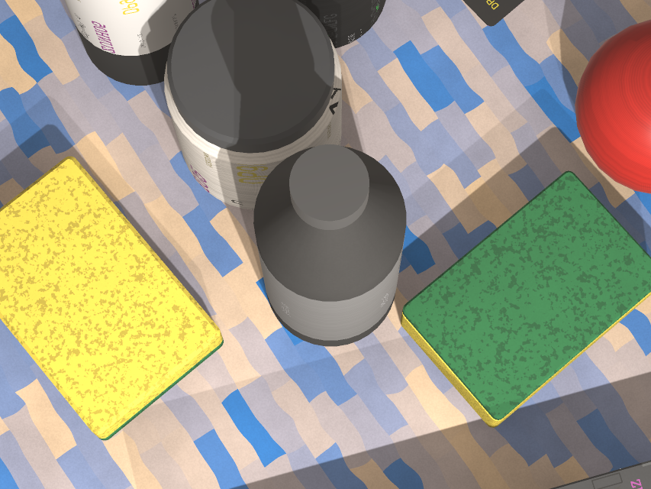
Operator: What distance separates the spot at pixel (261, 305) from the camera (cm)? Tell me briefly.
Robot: The spot at pixel (261, 305) is at a depth of 74.8cm.
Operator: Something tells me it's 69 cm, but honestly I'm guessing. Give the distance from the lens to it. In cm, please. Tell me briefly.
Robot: The depth of the spot at pixel (261, 305) is 74.8cm.
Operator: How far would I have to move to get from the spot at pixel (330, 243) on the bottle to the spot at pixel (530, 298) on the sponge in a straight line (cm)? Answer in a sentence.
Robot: Measured in 3D, the distance from the spot at pixel (330, 243) on the bottle to the spot at pixel (530, 298) on the sponge is 14cm.
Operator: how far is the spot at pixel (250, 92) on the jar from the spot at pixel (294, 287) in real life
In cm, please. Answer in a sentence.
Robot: The Euclidean distance from the spot at pixel (250, 92) on the jar to the spot at pixel (294, 287) measures 9cm.
